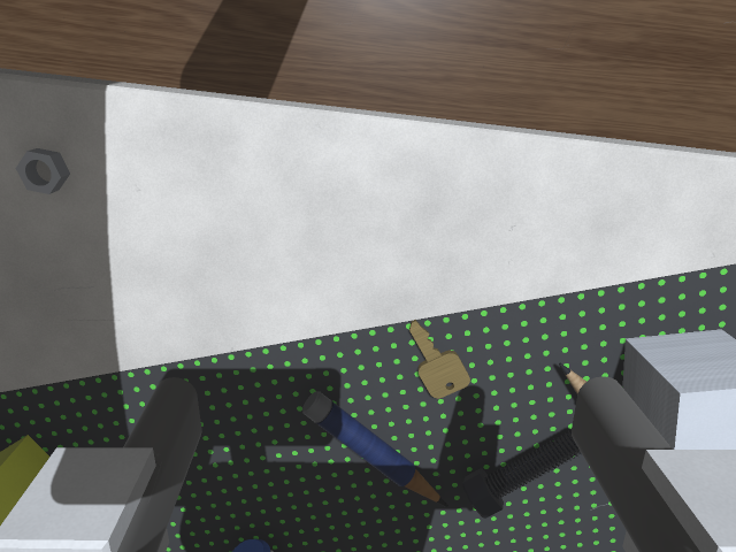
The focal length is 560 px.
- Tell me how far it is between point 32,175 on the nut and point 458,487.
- 9.7 inches
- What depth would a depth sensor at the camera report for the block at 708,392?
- 8.5 inches
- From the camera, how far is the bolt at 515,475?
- 10.5 inches
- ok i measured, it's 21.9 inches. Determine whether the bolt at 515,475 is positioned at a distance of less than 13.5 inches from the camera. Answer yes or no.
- no
